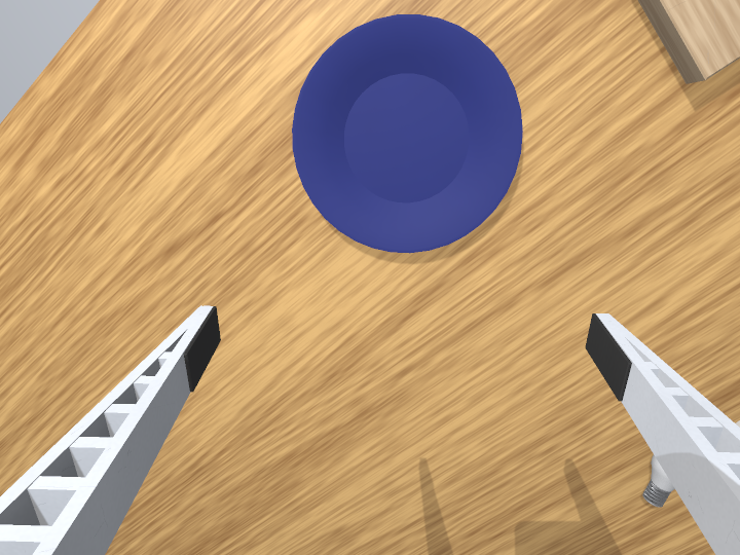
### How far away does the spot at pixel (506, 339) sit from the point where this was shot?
Roughly 439 mm

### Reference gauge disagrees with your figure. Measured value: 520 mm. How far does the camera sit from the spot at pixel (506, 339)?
520 mm

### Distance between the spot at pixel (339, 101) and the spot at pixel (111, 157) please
Roughly 243 mm

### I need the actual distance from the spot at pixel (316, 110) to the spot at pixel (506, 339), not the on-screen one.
Roughly 283 mm

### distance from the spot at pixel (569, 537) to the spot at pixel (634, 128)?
Roughly 424 mm

